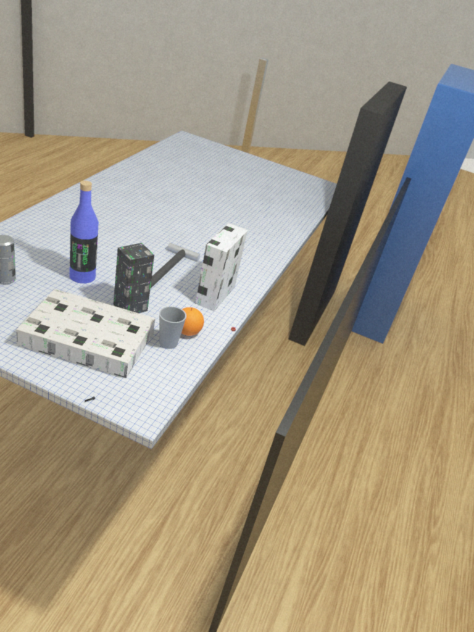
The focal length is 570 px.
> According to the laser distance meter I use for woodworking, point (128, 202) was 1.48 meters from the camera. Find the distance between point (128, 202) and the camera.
1.48 meters
